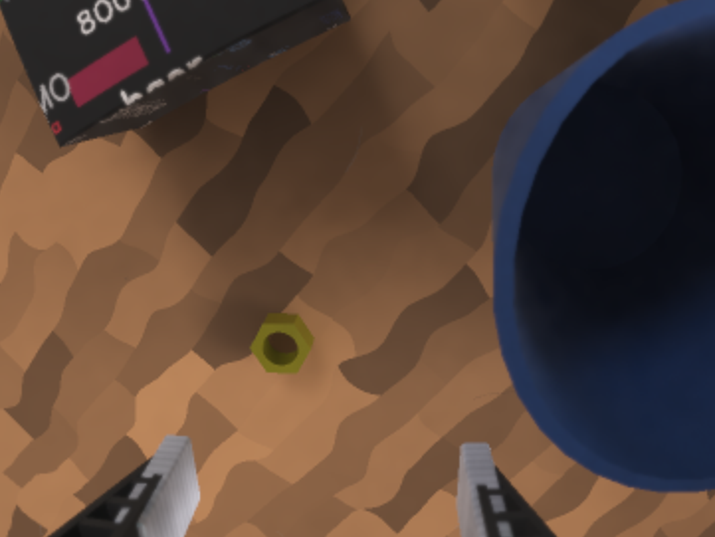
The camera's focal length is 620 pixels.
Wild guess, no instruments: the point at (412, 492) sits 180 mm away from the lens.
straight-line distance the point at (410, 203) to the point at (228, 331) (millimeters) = 69
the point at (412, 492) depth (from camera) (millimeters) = 203
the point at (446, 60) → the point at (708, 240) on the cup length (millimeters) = 86
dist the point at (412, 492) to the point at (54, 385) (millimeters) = 133
